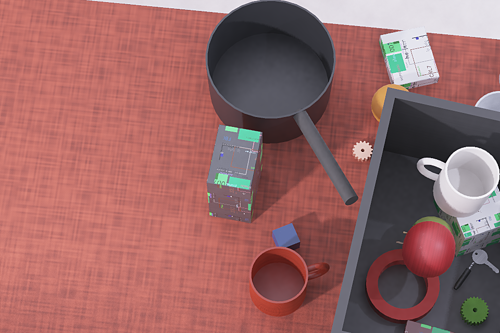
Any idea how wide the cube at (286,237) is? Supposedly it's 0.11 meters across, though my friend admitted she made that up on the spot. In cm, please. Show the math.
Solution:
Depth ≈ 221.2 cm
Edge pixels: (275, 243), (297, 234)
Span in the image = √((297 - 275)² + (243 - 234)²) = 24 px
Focal length ≈ 1450 px
True span = depth × span in the image / focal length = 221.2 × 24 / 1450 = 3.7 cm
